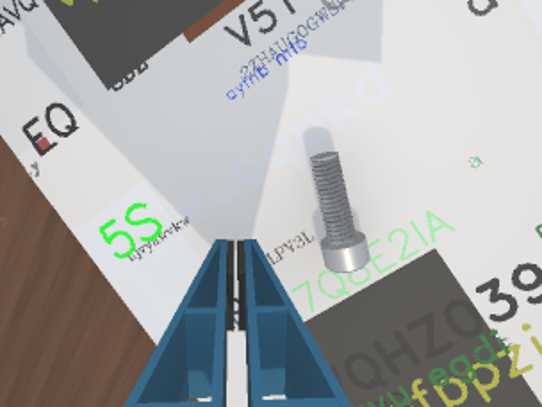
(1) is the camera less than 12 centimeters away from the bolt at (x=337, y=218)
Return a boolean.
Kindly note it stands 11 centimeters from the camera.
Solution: true
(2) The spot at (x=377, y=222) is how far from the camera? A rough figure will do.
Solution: 12 centimeters
